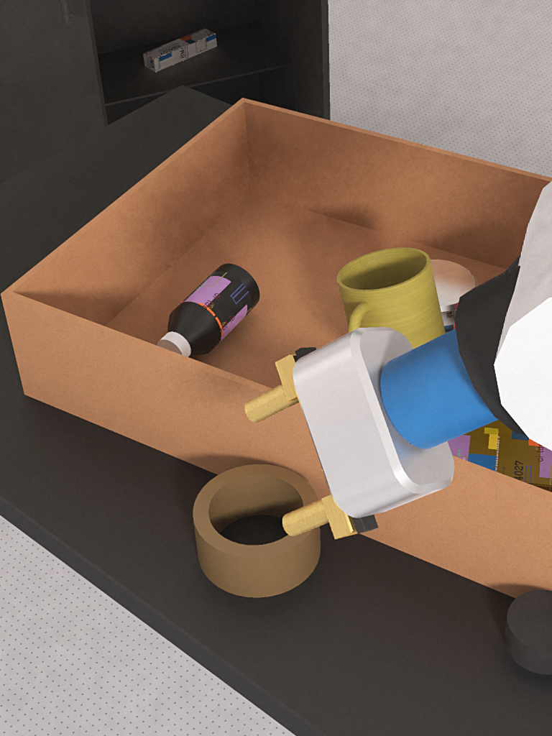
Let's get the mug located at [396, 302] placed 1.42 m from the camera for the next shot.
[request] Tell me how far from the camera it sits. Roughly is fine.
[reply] 1.08 m.
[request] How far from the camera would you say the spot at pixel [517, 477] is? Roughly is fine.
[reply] 1.04 m.
